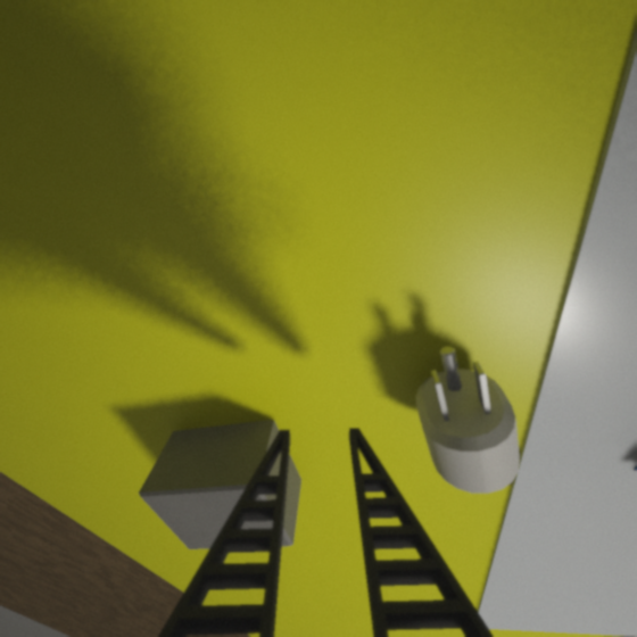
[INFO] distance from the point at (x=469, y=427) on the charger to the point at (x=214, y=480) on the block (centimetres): 9.9
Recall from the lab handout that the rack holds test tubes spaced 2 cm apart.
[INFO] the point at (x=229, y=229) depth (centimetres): 10.3
